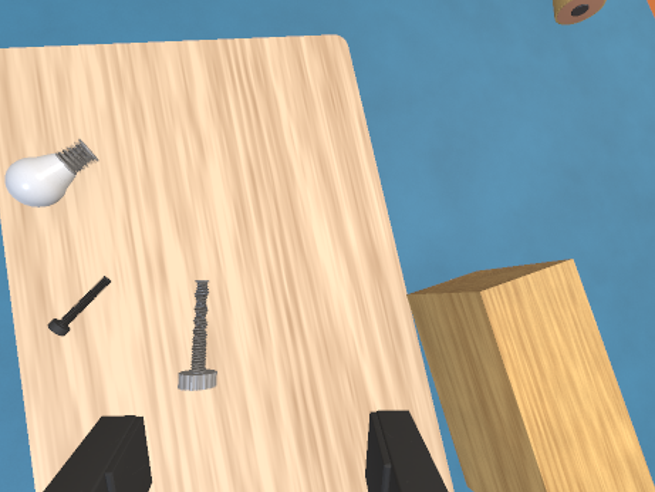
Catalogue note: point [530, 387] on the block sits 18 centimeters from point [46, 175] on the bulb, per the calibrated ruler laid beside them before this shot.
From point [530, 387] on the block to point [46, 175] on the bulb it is 18 centimeters.
